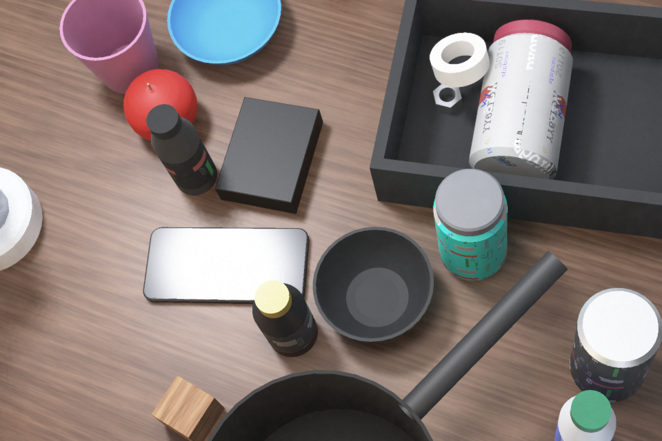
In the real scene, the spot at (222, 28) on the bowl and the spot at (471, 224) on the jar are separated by 15.8 inches, point to point.
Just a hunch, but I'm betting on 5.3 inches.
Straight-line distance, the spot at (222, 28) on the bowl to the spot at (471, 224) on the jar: 15.8 inches.
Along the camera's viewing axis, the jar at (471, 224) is 36.5 inches out.
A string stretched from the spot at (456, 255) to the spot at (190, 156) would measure 10.5 inches.
